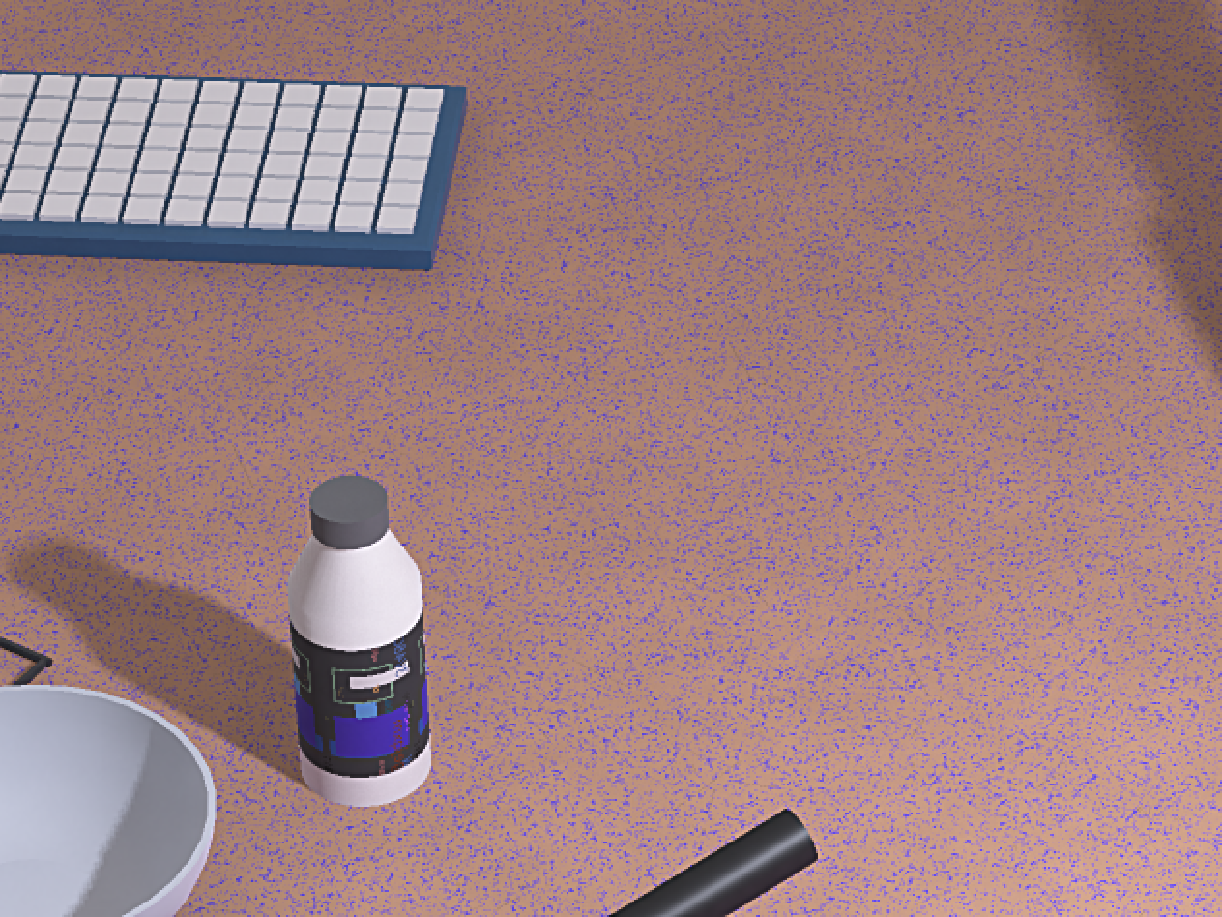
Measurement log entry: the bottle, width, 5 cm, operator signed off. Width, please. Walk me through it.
Actual span ≈ 5.0 cm (given)
There's nothing to calculate: the width is 5.0 cm.
